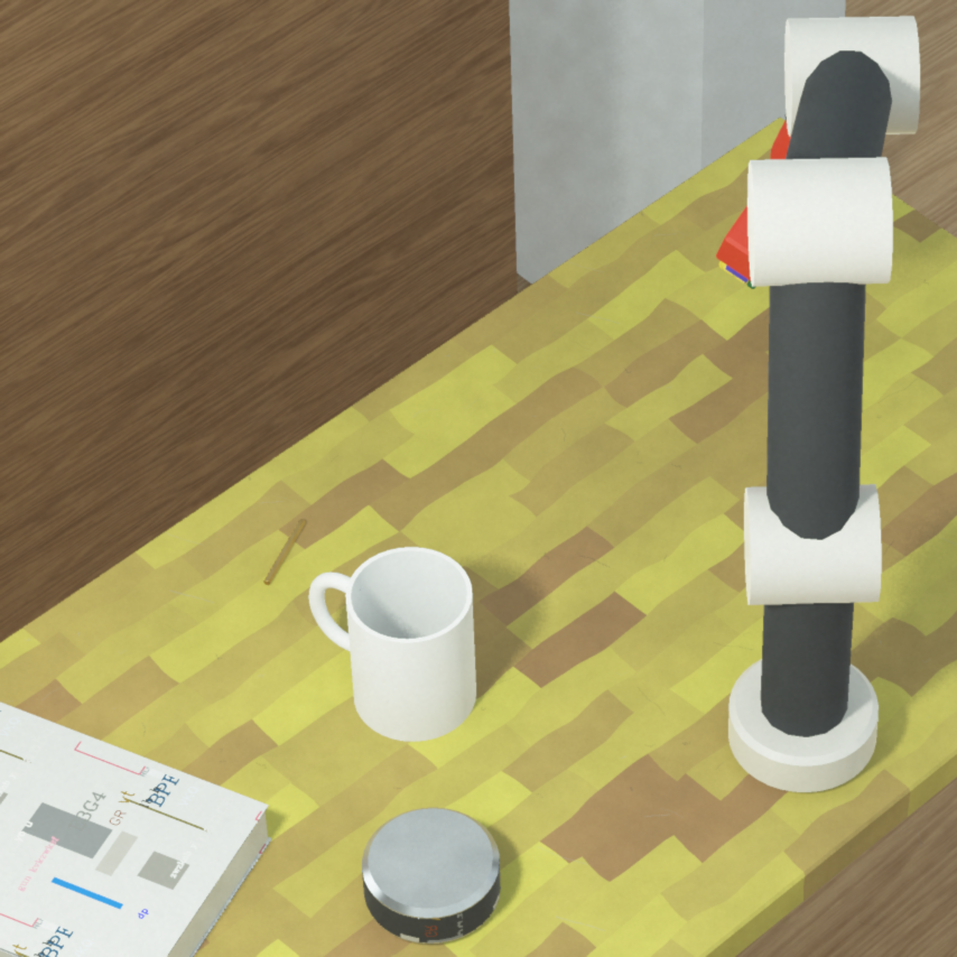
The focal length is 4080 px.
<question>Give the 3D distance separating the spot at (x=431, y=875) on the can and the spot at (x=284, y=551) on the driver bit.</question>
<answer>Approx. 0.31 meters</answer>
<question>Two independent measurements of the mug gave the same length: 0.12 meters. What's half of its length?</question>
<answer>0.06 meters</answer>
